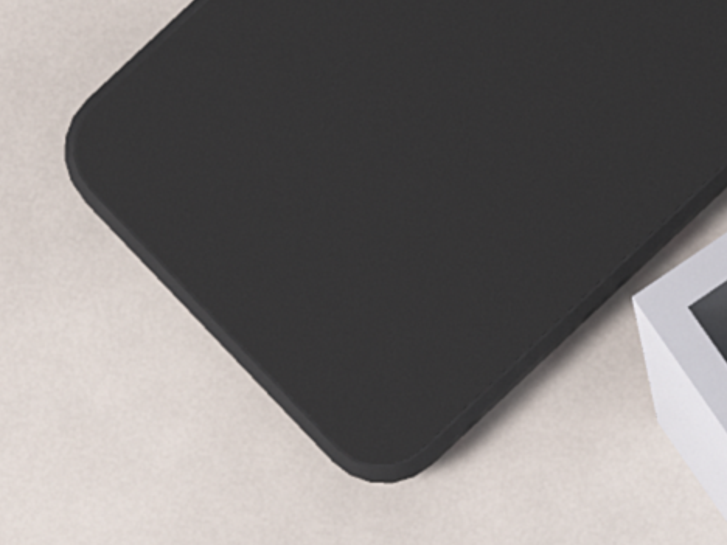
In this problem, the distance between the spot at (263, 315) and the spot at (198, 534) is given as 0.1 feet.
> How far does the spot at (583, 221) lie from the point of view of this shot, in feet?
3.6 feet.
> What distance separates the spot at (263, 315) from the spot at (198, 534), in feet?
0.1 feet.
